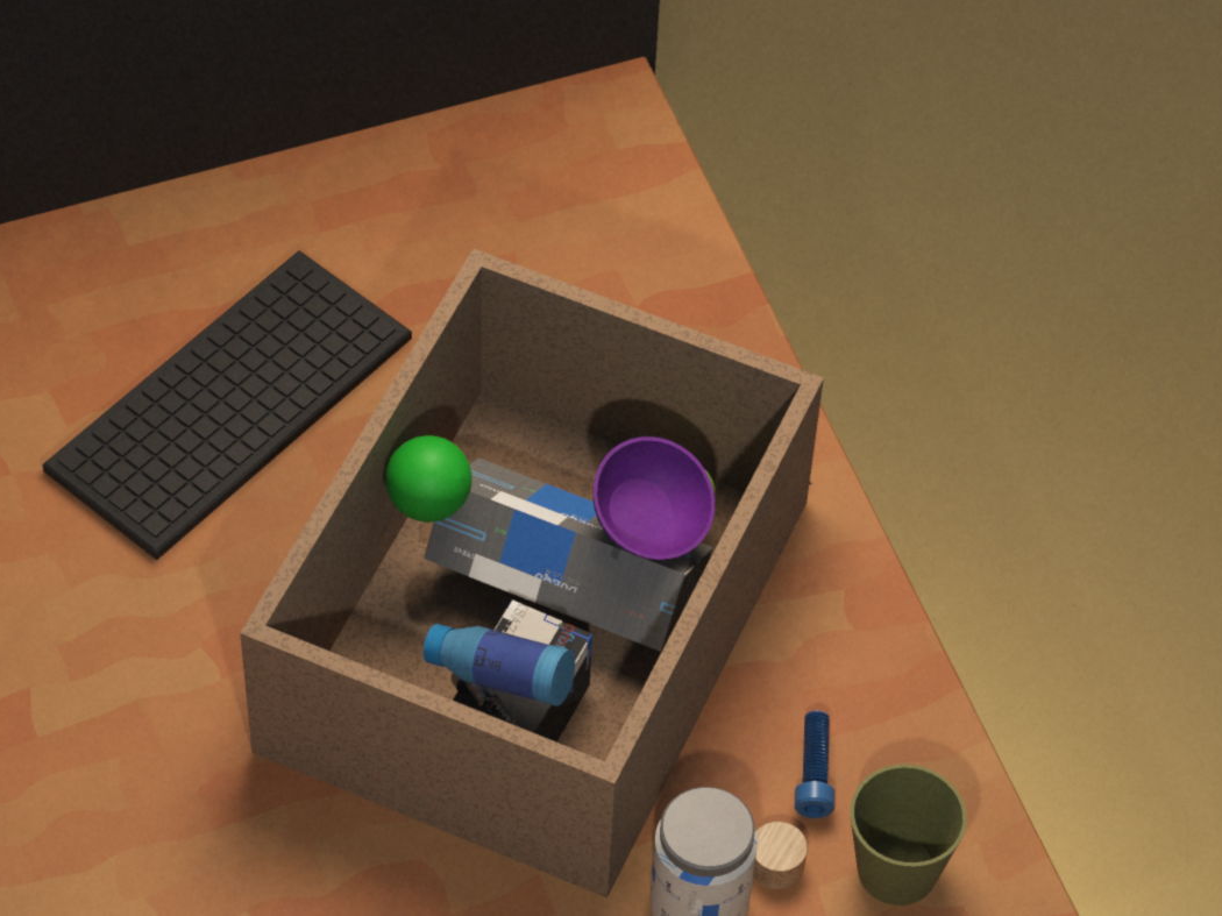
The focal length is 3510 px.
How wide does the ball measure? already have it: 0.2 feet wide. 0.2 feet.
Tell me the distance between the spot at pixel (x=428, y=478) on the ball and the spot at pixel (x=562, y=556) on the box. 0.4 feet.
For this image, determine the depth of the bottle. 8 feet.
